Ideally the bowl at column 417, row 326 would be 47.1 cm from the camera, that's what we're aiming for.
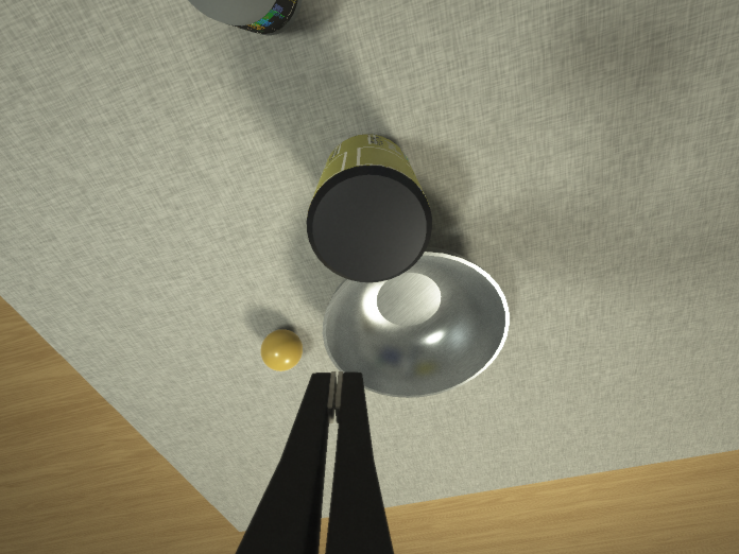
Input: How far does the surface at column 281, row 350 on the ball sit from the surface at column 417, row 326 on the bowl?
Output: 14.2 cm
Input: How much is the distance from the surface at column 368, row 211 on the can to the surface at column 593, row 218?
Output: 23.7 cm
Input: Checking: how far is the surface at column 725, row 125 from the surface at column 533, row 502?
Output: 210.6 cm
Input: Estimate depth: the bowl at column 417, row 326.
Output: 37.5 cm
